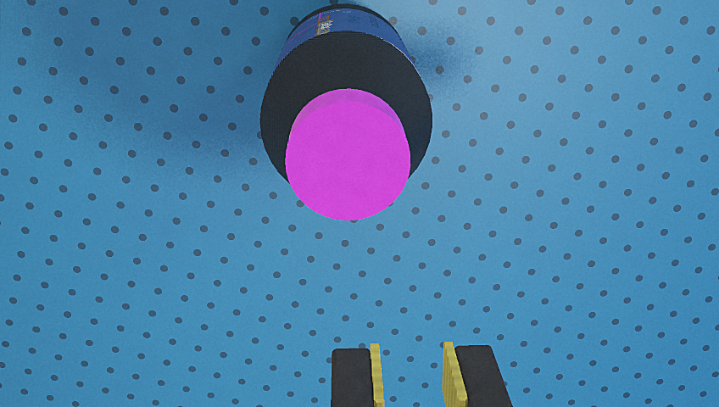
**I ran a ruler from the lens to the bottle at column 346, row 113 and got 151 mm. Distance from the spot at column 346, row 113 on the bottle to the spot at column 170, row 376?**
187 mm.

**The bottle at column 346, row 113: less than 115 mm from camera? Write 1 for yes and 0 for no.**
0

